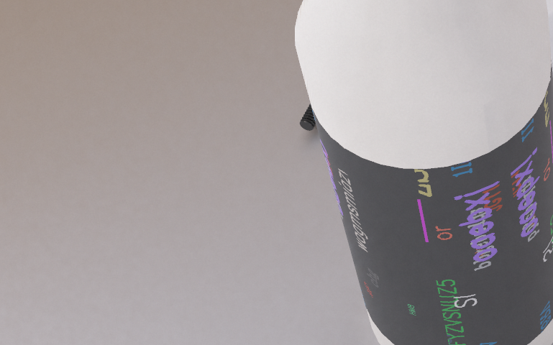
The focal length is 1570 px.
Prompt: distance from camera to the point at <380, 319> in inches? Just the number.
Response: 20.6

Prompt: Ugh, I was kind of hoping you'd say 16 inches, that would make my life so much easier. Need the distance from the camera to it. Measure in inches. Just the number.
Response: 20.6

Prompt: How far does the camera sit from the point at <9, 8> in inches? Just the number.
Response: 26.6

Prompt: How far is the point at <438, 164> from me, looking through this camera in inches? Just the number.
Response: 16.8

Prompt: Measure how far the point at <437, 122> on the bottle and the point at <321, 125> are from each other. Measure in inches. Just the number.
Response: 1.7

